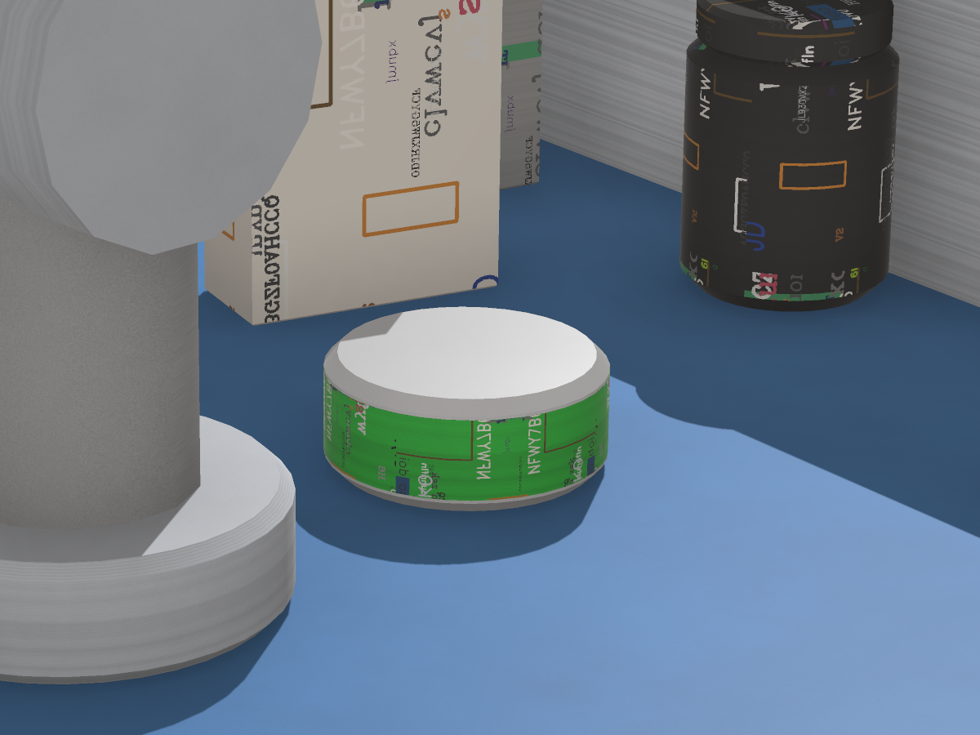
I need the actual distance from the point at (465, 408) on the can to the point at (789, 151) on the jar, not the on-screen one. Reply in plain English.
About 0.2 m.

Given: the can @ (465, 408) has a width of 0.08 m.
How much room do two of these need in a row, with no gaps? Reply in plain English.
That would be 0.16 m.

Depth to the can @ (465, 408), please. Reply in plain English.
1.15 m from the camera.

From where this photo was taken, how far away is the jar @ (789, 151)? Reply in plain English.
That's 1.29 m.

